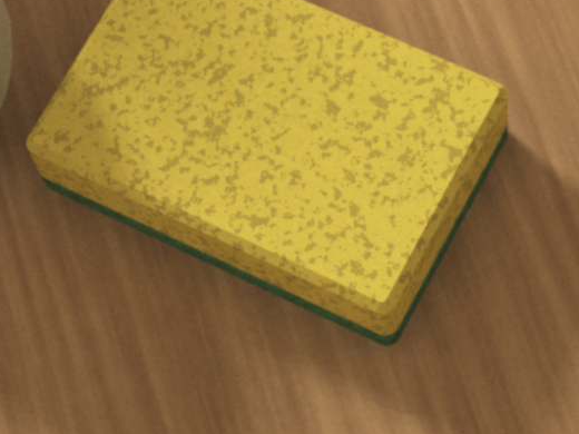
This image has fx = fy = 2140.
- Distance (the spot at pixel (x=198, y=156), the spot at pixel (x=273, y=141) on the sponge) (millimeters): 17
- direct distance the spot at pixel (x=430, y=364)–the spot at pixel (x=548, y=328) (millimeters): 28
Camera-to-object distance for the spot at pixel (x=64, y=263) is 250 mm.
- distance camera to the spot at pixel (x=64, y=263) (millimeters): 250
